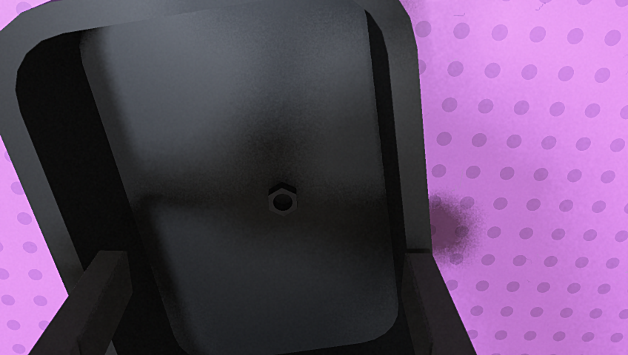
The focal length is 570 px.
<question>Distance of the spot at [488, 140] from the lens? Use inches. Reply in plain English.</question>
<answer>It's 7.8 in away.</answer>
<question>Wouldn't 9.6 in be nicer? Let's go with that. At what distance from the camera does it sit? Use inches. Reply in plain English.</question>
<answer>The camera is 7.8 in from the spot at [488, 140].</answer>
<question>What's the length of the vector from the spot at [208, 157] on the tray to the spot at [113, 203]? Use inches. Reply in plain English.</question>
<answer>The distance is about 1.3 in.</answer>
